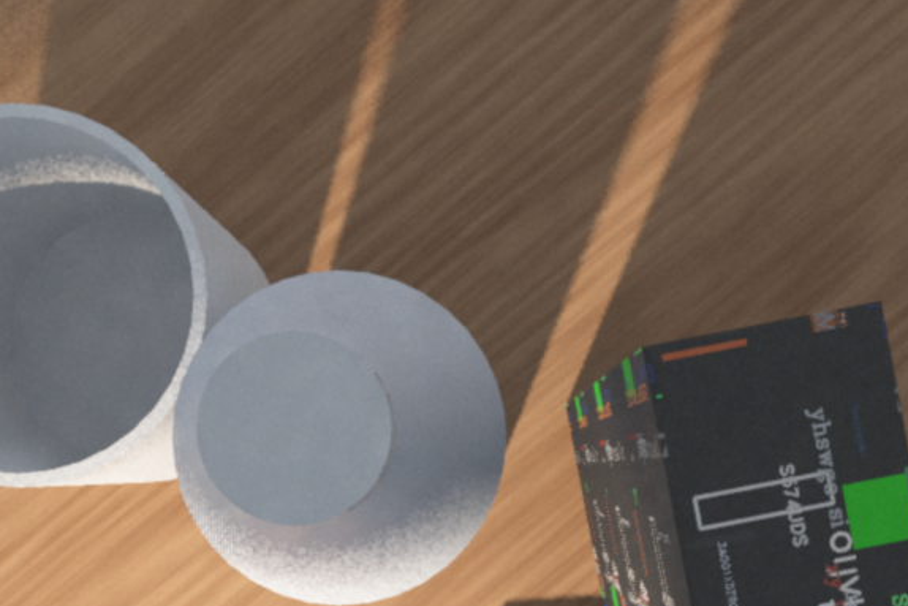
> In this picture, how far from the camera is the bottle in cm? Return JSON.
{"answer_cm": 19.4}
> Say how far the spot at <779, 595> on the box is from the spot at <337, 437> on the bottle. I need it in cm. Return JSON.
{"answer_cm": 7.5}
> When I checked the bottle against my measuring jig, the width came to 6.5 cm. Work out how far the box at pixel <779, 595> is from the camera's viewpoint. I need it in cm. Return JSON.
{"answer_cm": 20.2}
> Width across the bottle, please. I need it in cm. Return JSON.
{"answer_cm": 6.5}
